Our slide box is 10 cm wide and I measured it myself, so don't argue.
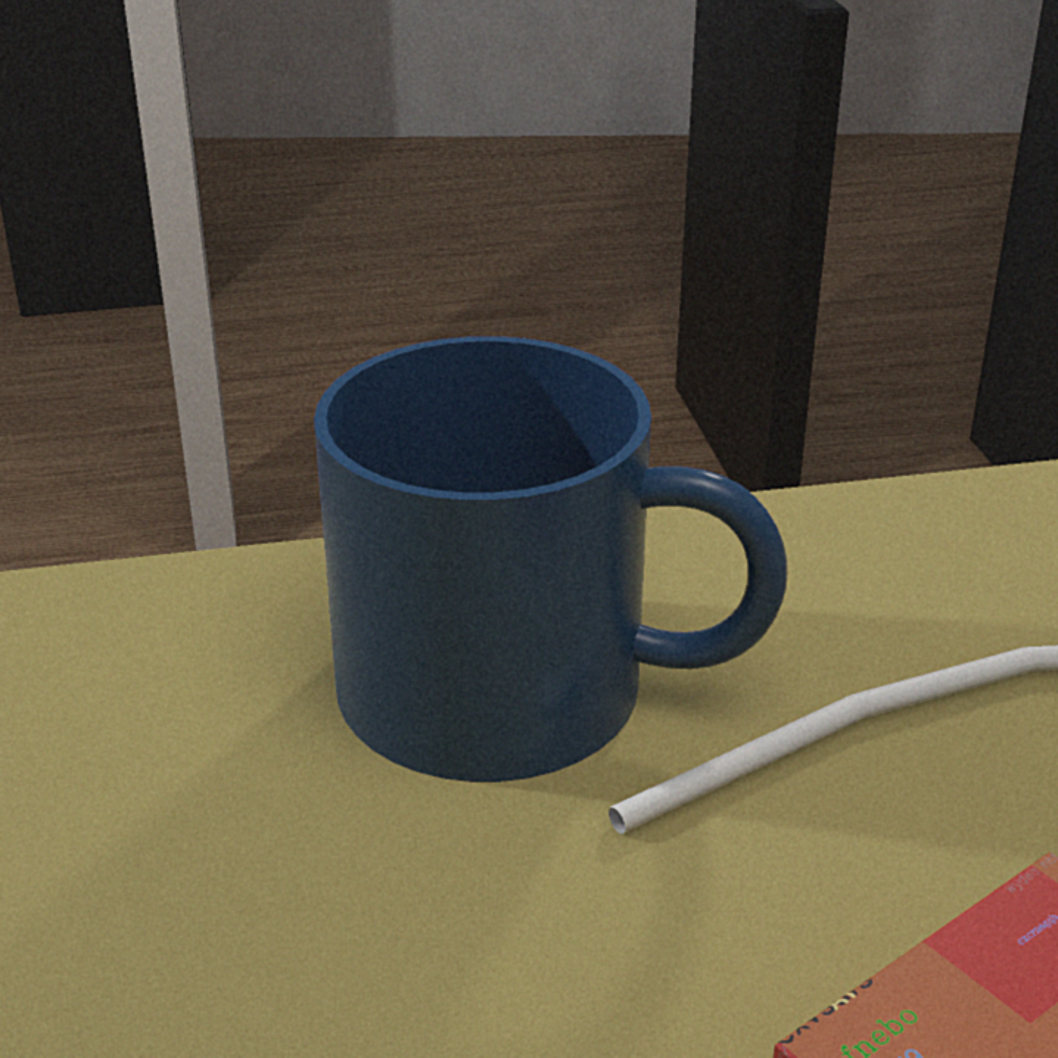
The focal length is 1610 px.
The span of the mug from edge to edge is 11 cm.
